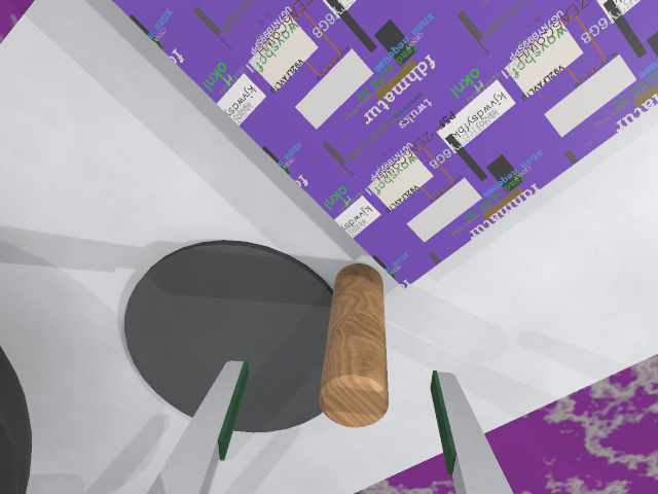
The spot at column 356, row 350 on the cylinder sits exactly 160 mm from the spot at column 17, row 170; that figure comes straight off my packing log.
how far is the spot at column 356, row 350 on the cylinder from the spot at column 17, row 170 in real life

160 mm.

